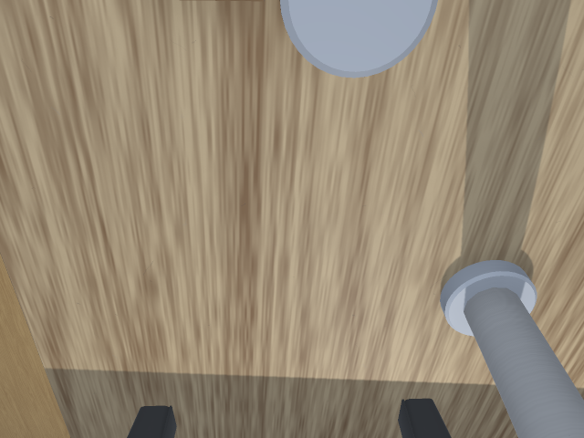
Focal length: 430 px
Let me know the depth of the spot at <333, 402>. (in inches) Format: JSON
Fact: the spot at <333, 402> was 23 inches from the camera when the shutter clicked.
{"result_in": 23}
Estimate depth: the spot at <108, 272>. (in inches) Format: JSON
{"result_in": 17.9}
